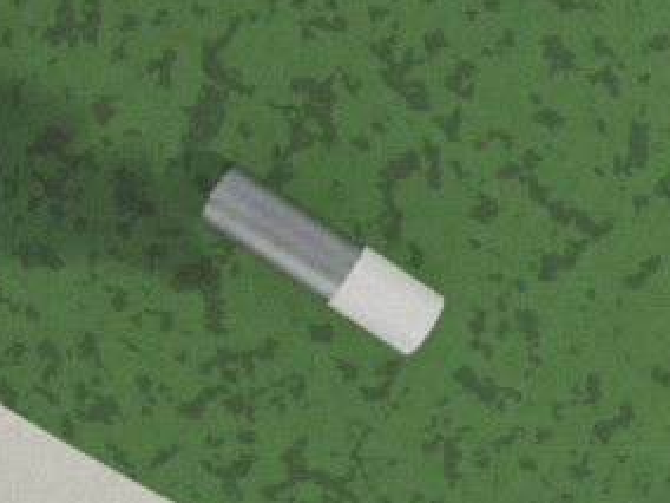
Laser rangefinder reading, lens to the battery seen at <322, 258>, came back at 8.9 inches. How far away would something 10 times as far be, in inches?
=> 89
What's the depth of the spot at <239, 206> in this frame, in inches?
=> 8.9
